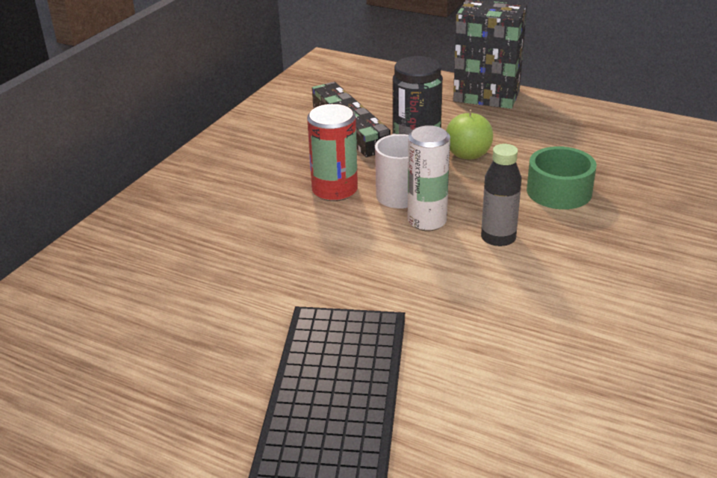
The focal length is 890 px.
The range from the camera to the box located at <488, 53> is 56.2 inches.
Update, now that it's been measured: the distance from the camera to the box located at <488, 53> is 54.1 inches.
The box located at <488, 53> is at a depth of 54.1 inches.
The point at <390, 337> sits 37.4 inches from the camera.
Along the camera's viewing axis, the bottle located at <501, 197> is 42.1 inches out.
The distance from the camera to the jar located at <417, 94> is 47.2 inches.
